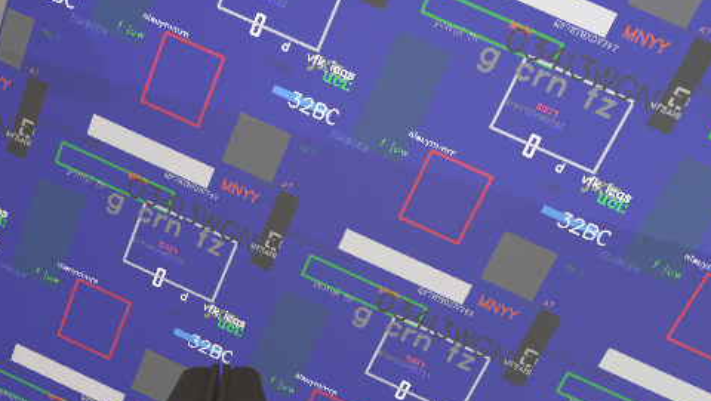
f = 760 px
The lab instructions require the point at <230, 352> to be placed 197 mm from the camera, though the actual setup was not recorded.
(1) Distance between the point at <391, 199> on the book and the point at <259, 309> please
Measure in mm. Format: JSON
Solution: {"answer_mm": 34}
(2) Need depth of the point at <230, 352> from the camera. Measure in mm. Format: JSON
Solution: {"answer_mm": 150}
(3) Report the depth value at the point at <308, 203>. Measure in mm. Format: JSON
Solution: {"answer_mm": 142}
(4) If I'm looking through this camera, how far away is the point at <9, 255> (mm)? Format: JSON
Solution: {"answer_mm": 149}
